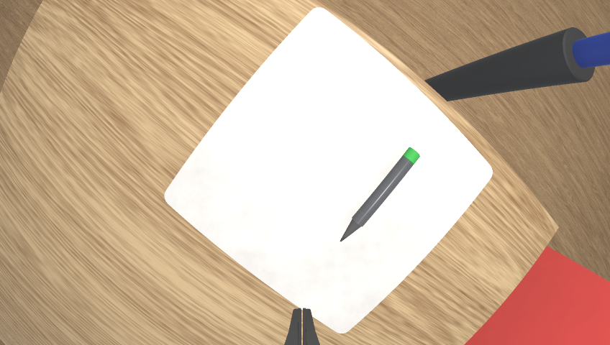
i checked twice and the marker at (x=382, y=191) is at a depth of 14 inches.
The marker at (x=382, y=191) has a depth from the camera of 14 inches.
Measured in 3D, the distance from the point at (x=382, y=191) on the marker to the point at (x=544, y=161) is 55 inches.
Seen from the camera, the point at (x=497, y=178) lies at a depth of 15 inches.
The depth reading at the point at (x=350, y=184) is 15 inches.
